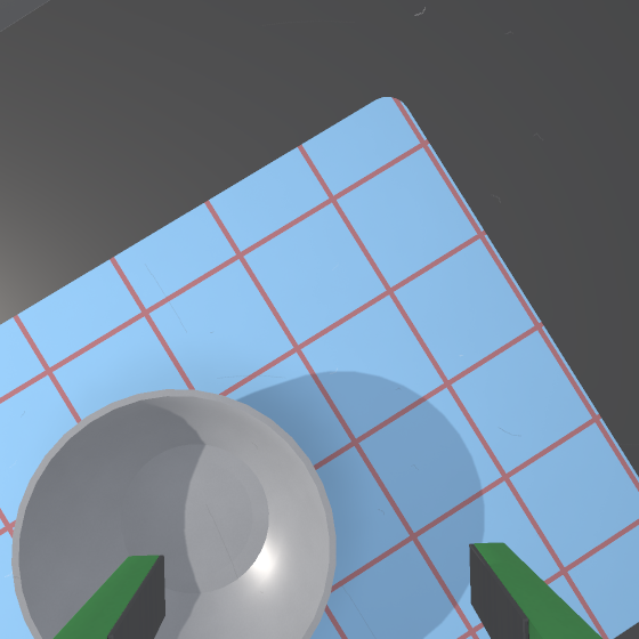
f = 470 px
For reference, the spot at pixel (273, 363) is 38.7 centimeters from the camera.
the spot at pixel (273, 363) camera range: 38.7 centimeters.
